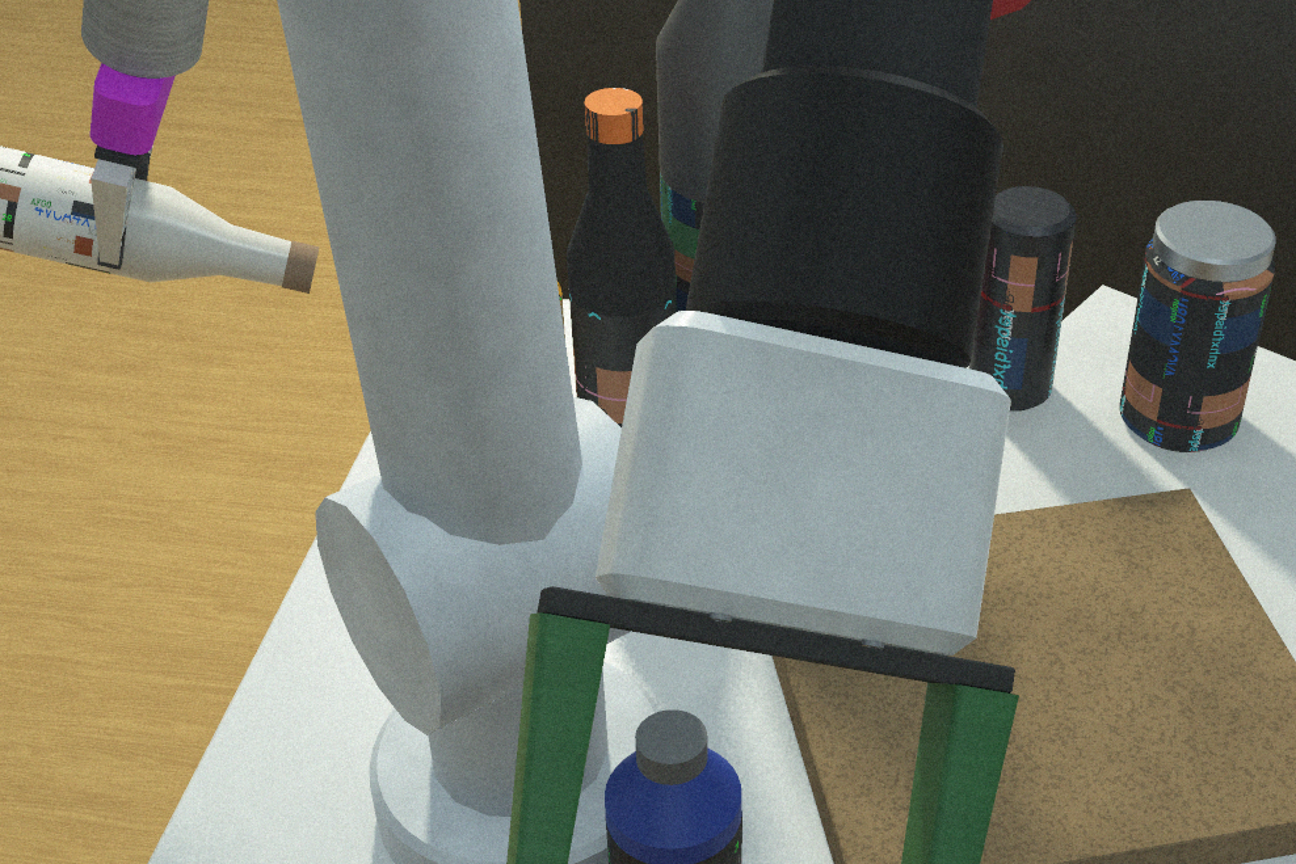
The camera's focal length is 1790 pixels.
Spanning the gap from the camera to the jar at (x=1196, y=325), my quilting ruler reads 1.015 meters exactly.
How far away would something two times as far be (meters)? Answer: 2.03 meters.
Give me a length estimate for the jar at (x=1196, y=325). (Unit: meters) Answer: Approximately 0.149 meters.
